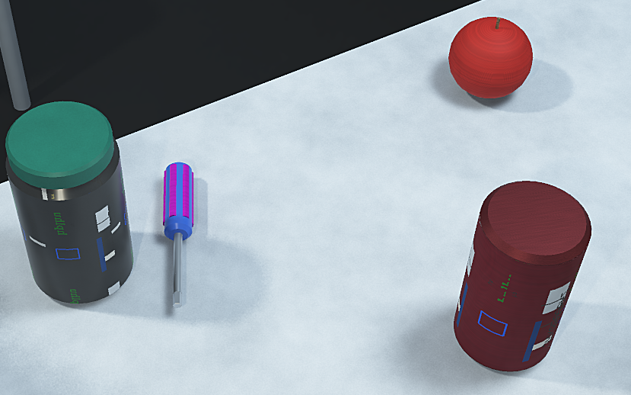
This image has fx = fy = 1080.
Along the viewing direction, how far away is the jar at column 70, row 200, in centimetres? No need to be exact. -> 66 centimetres.
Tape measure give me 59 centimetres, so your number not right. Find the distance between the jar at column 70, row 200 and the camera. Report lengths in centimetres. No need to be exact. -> 59 centimetres.
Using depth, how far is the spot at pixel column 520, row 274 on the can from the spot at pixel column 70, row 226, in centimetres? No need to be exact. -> 25 centimetres.
